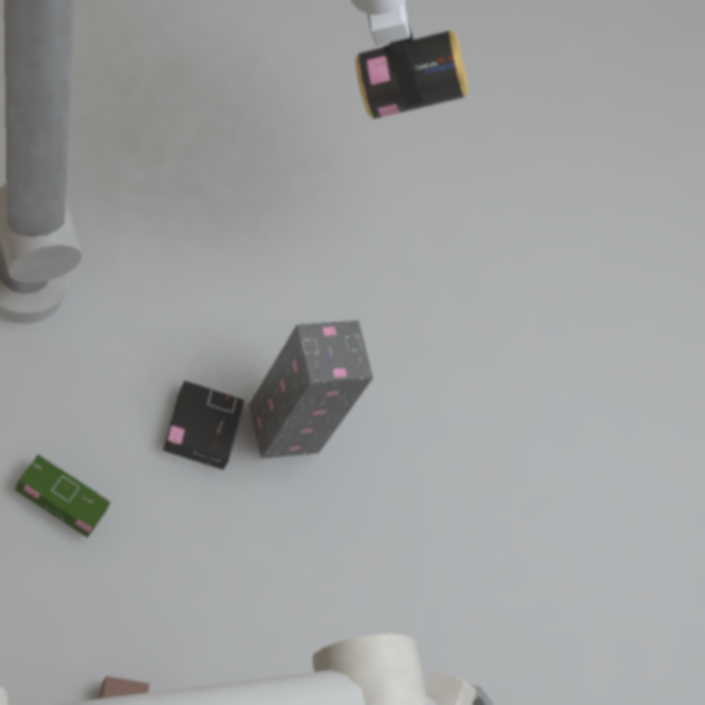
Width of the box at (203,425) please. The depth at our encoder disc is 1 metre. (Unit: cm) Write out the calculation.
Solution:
Distance ≈ 202.1 cm
Opposite edges: (172, 416), (235, 434)
Apparent size = √((235 - 172)² + (434 - 416)²) = 66 px
Focal length ≈ 1740 px
Actual size = distance × apparent size / focal length = 202.1 × 66 / 1740 = 7.7 cm
